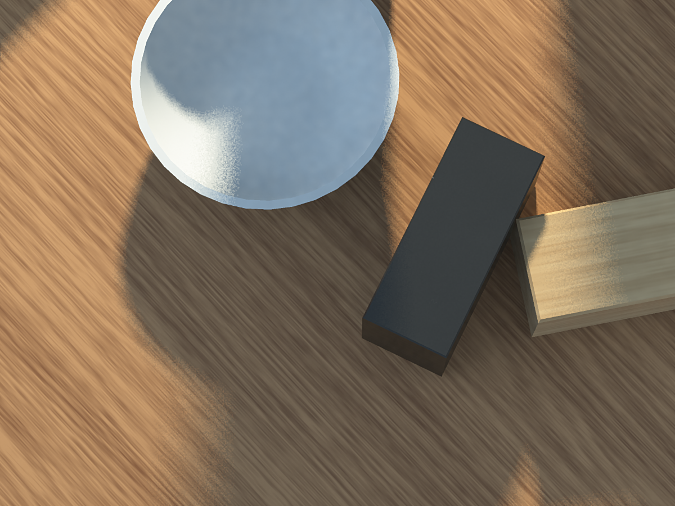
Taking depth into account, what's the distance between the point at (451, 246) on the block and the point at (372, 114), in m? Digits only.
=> 0.061
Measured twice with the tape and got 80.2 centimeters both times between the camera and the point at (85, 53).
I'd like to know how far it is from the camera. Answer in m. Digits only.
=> 0.802
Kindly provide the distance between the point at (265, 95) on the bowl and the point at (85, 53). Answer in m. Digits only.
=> 0.065
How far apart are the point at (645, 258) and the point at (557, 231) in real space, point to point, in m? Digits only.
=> 0.03
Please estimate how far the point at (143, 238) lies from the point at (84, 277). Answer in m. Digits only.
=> 0.024
